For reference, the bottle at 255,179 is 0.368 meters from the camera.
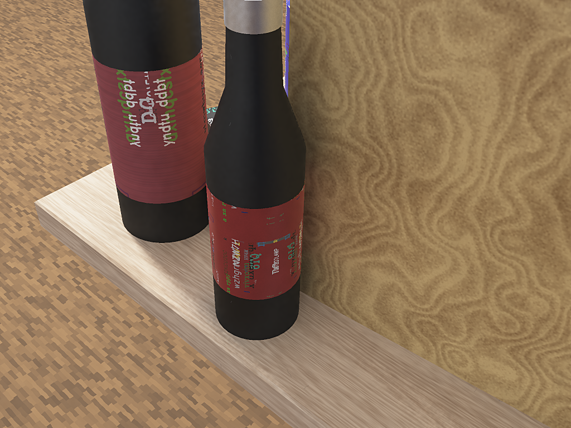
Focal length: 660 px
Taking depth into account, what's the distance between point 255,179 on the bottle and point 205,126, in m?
Roughly 0.147 meters.
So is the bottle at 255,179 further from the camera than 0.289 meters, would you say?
Yes.
